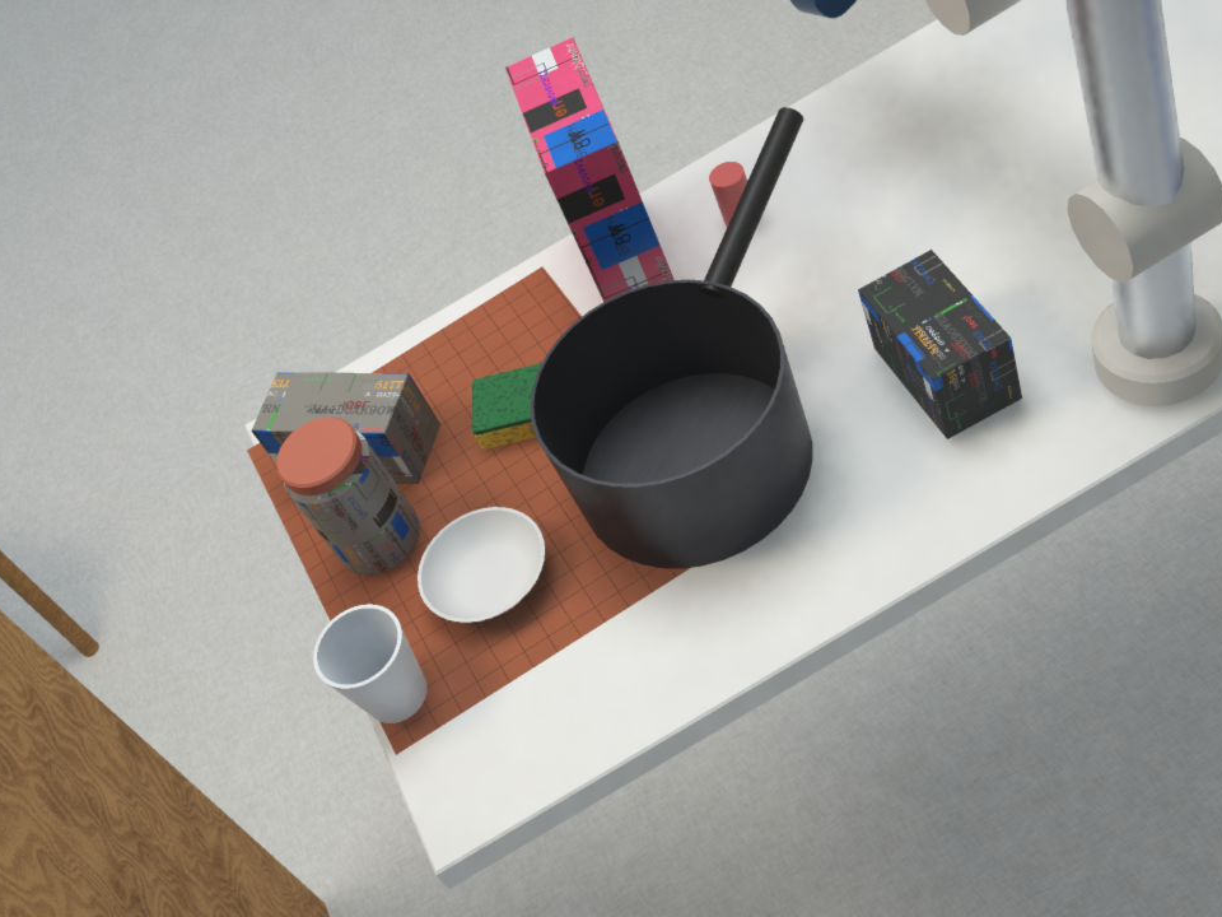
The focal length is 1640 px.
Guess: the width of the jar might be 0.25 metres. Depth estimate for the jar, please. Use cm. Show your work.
Actual size ≈ 7.3 cm
Edges: (311, 523), (385, 468)
Apparent size = √((385 − 311)² + (523 − 468)²) = 92 px
Depth = focal length × actual size ÷ apparent size = 1640 × 7.3 ÷ 92 = 130.1 cm
